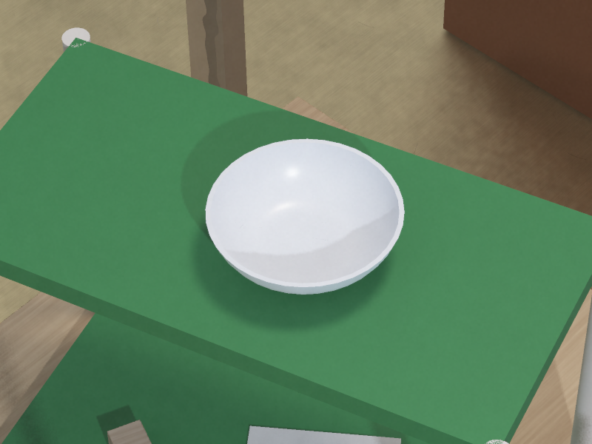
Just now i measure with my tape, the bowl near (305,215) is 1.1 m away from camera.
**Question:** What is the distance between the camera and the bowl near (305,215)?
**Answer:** 1.1 m

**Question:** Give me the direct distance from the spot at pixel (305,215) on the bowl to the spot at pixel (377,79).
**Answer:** 1.35 m

